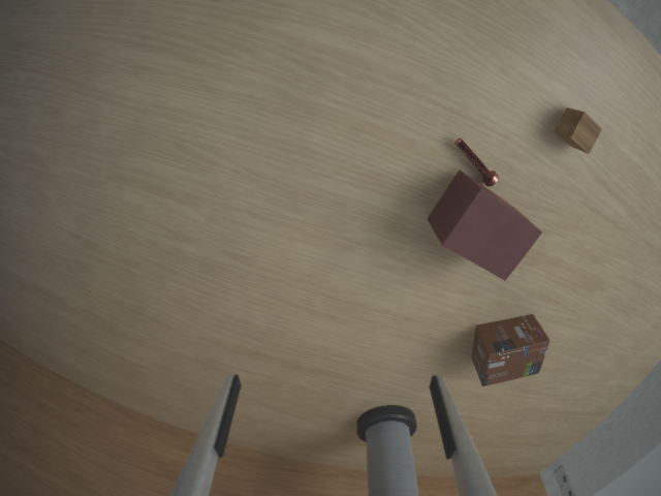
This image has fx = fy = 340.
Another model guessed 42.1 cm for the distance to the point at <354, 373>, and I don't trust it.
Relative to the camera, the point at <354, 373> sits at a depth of 41.7 cm.
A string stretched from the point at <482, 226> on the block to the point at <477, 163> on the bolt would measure 6.1 cm.
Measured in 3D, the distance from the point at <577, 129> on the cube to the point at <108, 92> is 43.5 cm.
